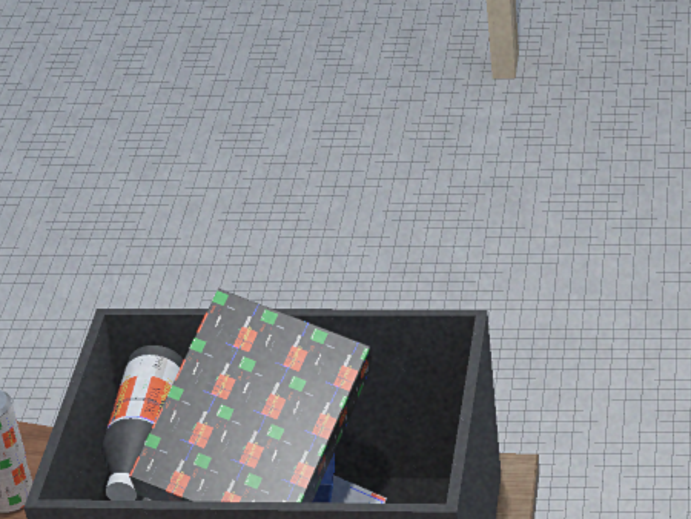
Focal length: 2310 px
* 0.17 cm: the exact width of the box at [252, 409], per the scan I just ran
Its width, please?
0.17 cm can't be right. It looks like about 0.17 m.
